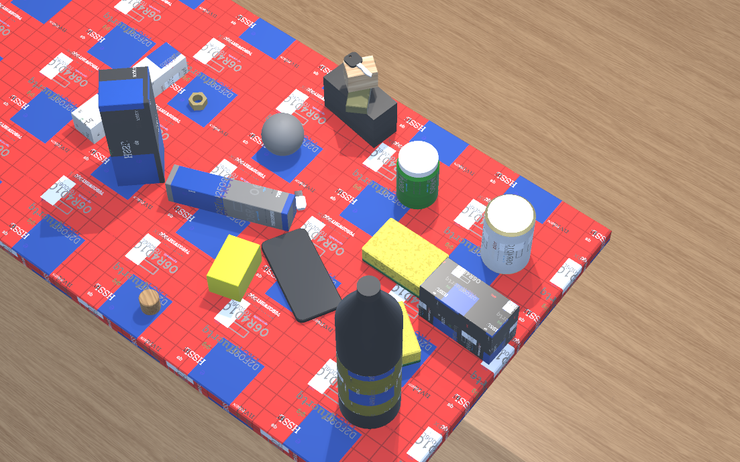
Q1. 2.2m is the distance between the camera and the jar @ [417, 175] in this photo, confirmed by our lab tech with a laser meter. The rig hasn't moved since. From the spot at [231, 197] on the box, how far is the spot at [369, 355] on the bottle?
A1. Straight line: 0.44m.

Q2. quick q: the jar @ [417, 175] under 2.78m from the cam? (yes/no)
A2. Yes.

